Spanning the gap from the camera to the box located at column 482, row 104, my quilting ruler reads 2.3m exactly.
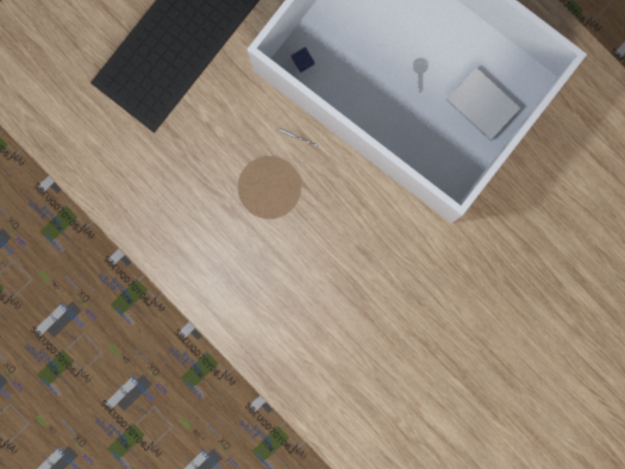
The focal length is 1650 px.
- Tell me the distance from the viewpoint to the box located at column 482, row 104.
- 2.3m.
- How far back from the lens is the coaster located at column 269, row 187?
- Around 2.32m.
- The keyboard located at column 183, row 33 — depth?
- Around 2.32m.
